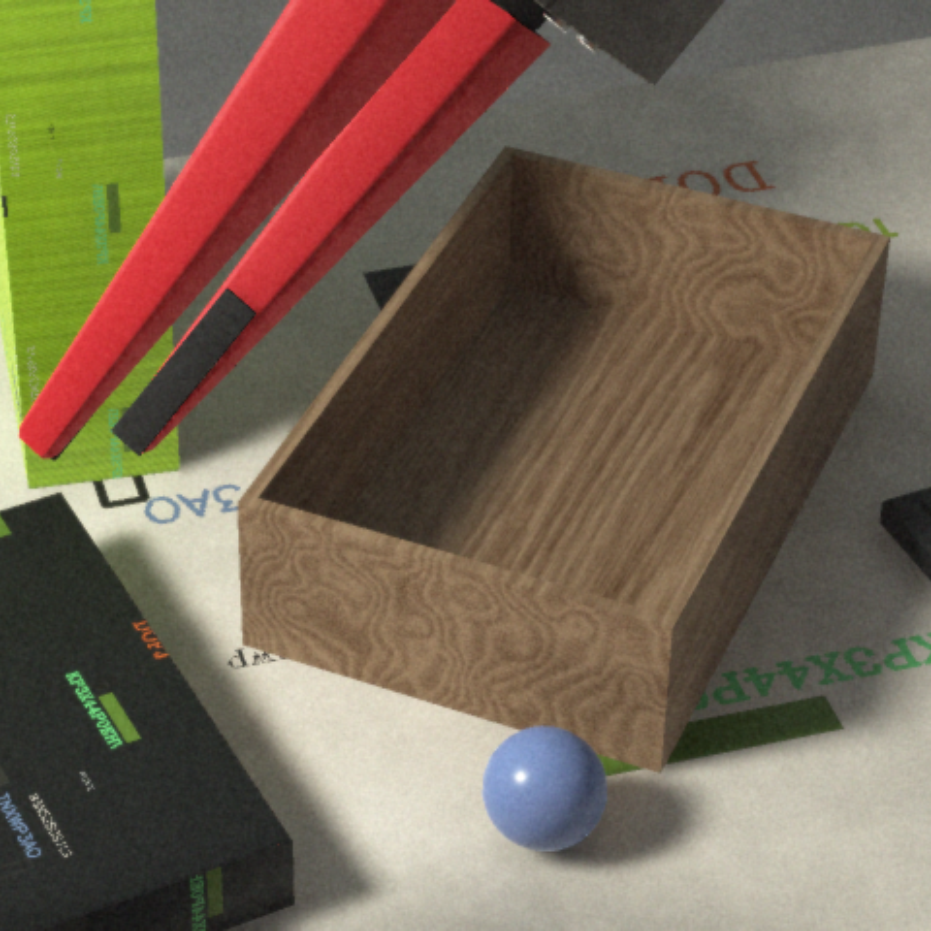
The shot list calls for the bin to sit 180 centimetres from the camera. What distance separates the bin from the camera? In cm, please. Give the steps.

Physical size ≈ 17.2 cm
Edge pixels: (337, 370), (798, 512)
Size in the image = √((798 − 337)² + (512 − 370)²) = 482 px
Focal length ≈ 3080 px
Depth = focal length × physical size ÷ size in the image = 3080 × 17.2 ÷ 482 = 109.9 cm
